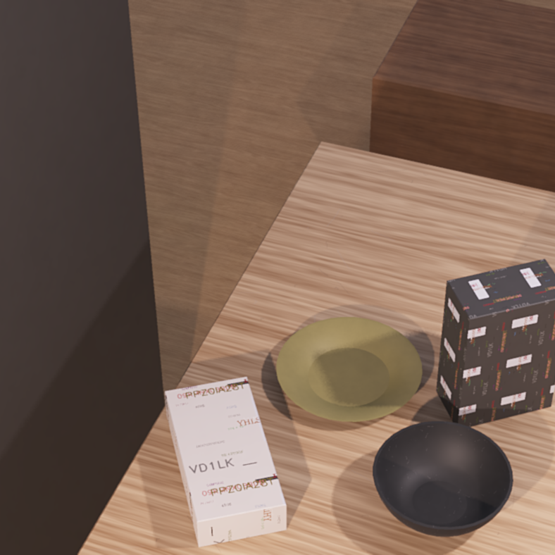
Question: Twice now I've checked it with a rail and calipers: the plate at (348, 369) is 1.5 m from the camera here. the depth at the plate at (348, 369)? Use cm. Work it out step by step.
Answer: Depth = 150.0 cm (given)
There's nothing to calculate: the depth is 150.0 cm.
